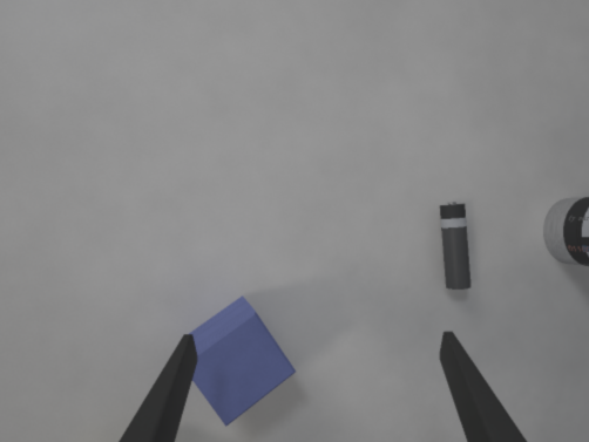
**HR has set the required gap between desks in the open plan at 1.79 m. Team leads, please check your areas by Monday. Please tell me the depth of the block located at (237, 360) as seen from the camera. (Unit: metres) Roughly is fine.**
Somewhere near 0.18 m.

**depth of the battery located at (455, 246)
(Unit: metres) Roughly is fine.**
That's 0.24 m.

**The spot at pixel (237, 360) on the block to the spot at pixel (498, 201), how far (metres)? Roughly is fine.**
0.19 m or so.

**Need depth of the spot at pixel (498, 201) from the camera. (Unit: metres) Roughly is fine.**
Around 0.27 m.

